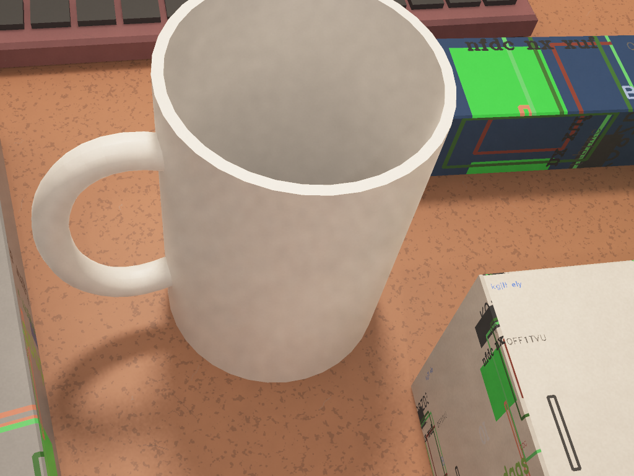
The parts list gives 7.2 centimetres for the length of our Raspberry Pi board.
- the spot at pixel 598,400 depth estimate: 18.7 centimetres.
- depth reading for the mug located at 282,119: 26.1 centimetres.
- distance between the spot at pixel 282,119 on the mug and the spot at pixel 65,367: 11.2 centimetres.
